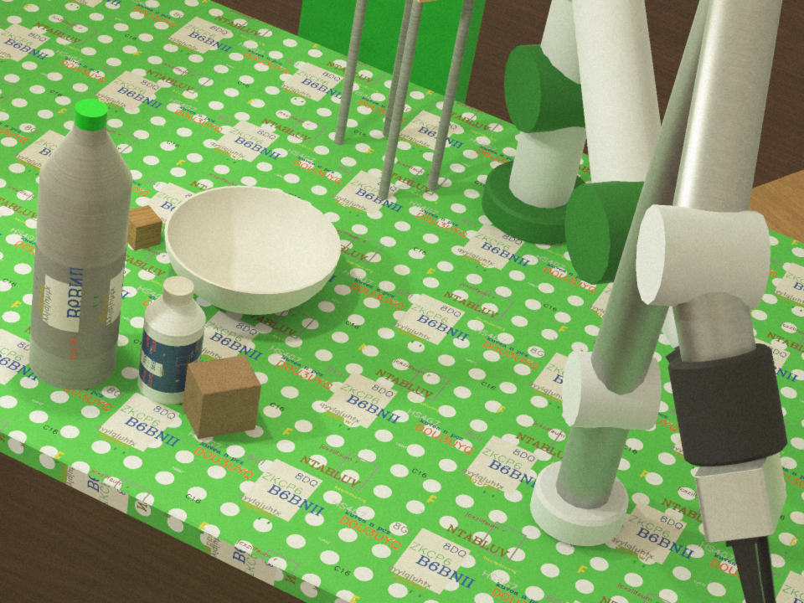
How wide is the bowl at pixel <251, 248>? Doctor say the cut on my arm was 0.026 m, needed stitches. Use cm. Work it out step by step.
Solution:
Distance from the camera ≈ 227.0 cm
Edges: (166, 250), (340, 250)
Size in the image = 340 - 166 = 174 px
Focal length ≈ 2140 px
Physical size = distance from the camera × size in the image / focal length = 227.0 × 174 / 2140 = 18.5 cm
